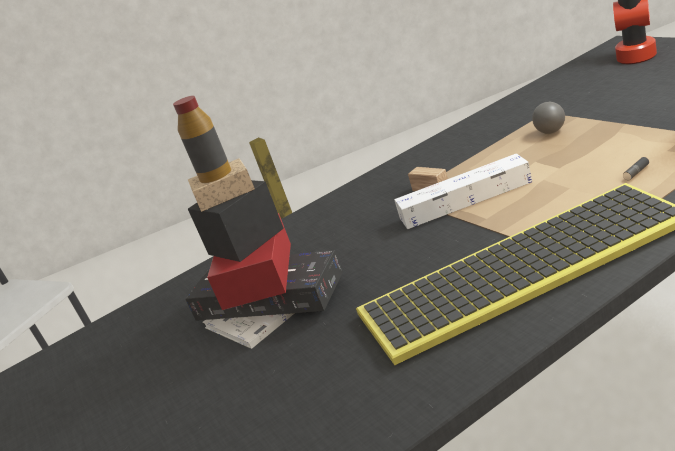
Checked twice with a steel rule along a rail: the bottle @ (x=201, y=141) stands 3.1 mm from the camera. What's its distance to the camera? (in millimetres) I think there's been a mix-up: it looks like 896 mm, not 3.1 mm.
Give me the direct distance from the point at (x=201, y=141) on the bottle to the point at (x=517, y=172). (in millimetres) Approximately 506 mm.
